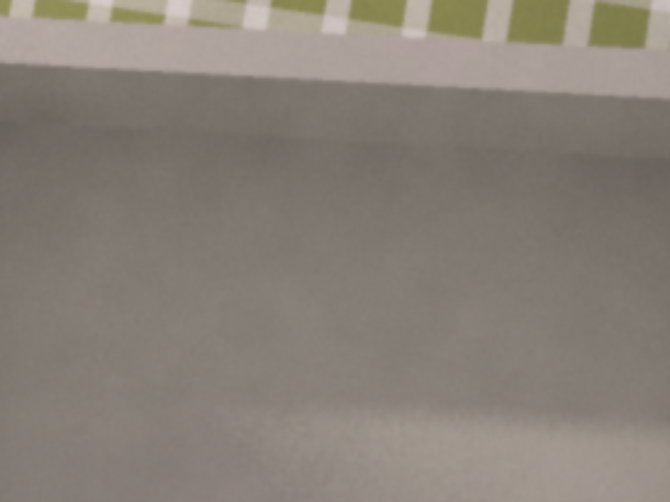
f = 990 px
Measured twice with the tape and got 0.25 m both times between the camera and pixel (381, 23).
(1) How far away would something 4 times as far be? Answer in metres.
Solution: 1 m
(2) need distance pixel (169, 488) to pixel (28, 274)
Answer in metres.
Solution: Around 0.063 m
